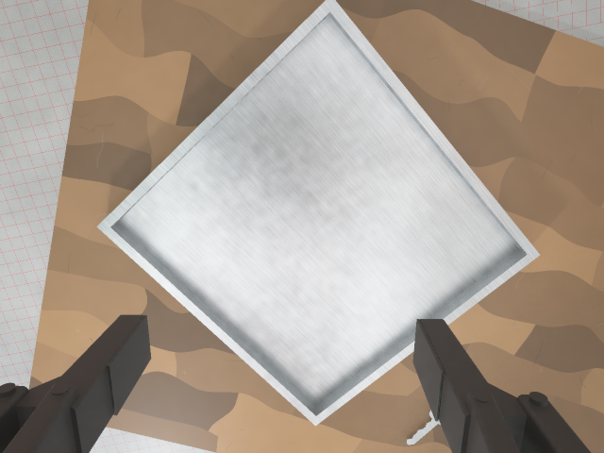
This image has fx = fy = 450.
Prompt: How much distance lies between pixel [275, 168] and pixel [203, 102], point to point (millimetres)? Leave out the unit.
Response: 63

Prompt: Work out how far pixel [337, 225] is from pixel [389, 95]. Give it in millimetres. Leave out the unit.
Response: 93

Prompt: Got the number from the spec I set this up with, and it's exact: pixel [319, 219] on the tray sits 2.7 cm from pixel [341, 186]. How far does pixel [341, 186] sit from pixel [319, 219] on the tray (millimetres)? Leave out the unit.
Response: 27

